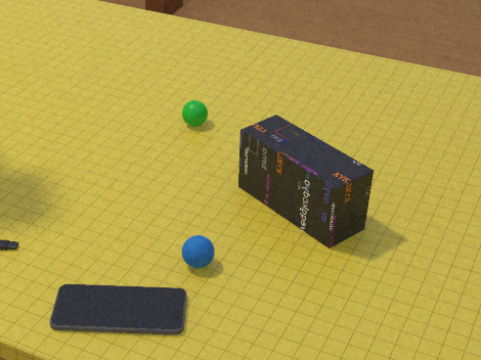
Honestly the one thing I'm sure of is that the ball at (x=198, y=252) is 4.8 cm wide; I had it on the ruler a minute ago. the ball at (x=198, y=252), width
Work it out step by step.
Physical size: about 4.8 cm (your figure)
So the width is 4.8 cm.
